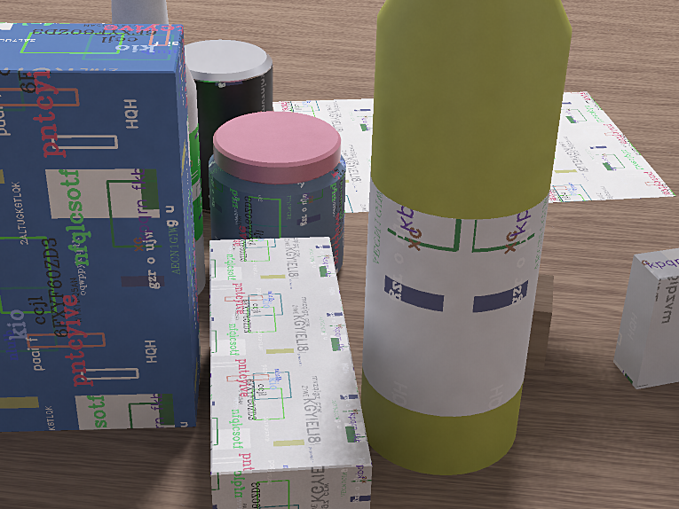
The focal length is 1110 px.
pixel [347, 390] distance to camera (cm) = 53
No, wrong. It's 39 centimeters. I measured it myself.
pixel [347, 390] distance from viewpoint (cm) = 39
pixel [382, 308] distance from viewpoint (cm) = 41
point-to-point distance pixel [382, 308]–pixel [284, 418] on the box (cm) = 6
